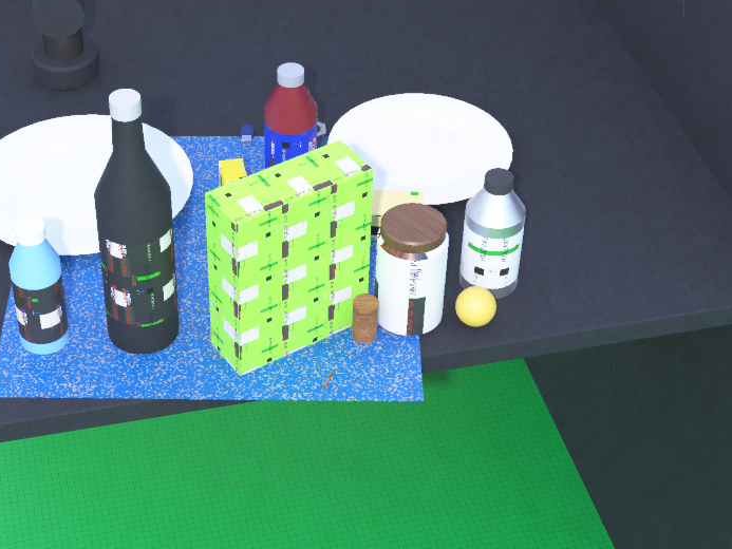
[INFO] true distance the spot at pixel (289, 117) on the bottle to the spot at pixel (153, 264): 0.9 feet
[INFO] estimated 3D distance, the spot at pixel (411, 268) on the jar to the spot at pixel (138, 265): 0.9 feet
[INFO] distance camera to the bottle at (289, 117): 5.9 feet
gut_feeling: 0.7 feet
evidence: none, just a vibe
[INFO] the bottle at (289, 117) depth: 5.9 feet
